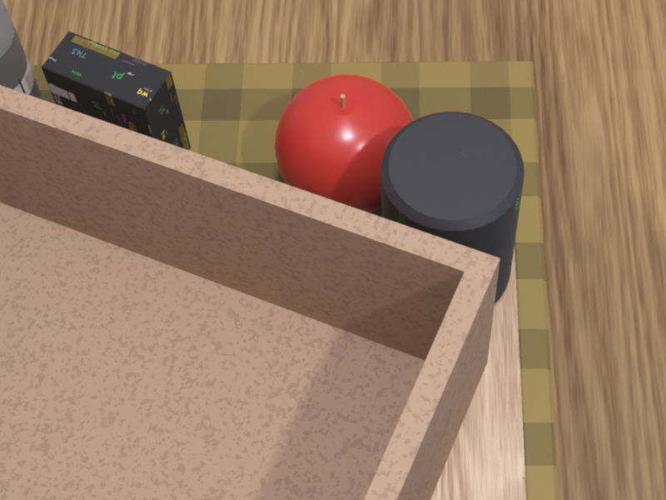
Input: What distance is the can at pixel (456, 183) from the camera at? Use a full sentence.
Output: The z-distance from the camera to the can at pixel (456, 183) is 0.66 m.
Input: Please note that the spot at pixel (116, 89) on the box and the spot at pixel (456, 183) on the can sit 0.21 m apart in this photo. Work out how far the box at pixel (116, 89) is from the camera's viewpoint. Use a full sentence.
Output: The camera is separated from the box at pixel (116, 89) by 0.733 m.
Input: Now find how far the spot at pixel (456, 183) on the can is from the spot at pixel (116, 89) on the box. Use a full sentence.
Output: Going straight from the spot at pixel (116, 89) on the box to the spot at pixel (456, 183) on the can covers 0.21 m.
